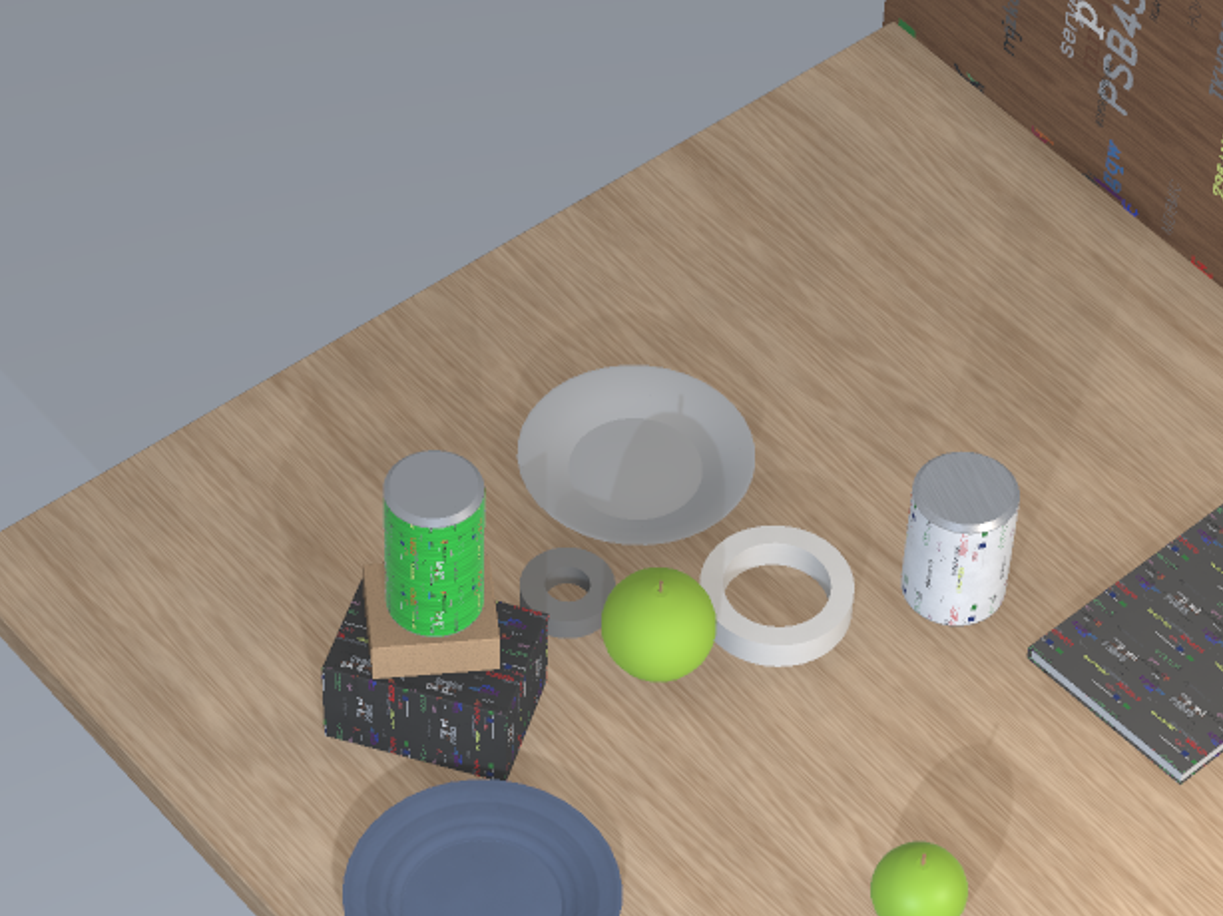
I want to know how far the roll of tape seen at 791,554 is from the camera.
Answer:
Approx. 2.96 meters
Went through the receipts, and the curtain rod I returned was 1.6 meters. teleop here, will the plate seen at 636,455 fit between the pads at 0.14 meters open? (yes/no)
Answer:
No
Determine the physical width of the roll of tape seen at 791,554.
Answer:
Approx. 0.1 meters
